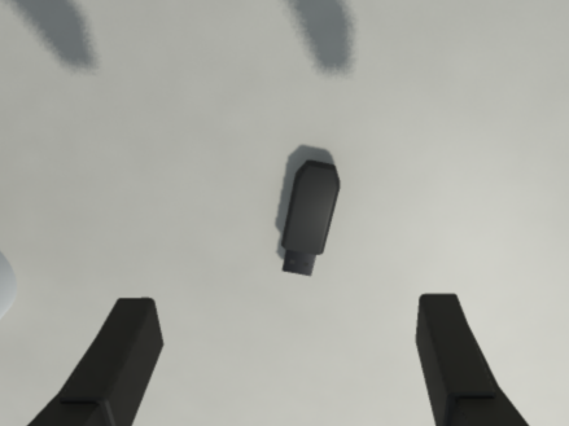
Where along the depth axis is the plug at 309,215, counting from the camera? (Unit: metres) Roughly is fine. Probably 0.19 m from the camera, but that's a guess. 0.18
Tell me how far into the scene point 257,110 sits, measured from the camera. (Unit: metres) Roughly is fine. 0.17
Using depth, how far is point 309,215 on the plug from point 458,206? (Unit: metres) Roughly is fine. 0.06
